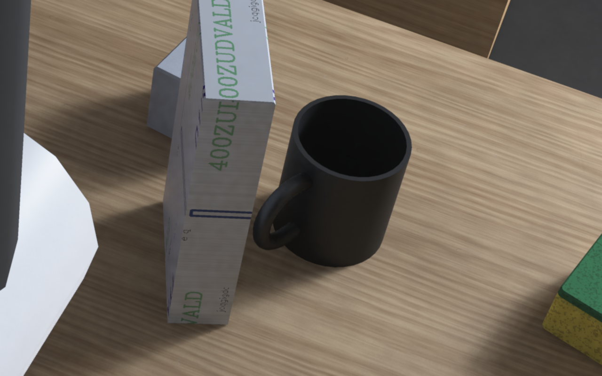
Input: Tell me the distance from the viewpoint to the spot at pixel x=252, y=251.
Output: Approximately 80.7 centimeters.
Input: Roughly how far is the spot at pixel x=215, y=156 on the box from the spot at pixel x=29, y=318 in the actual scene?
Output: Straight line: 18.6 centimeters.
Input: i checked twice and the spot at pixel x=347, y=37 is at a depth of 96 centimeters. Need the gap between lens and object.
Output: 96 centimeters from the camera.
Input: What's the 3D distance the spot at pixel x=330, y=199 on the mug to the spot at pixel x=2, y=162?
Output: It comes to 35.3 centimeters.
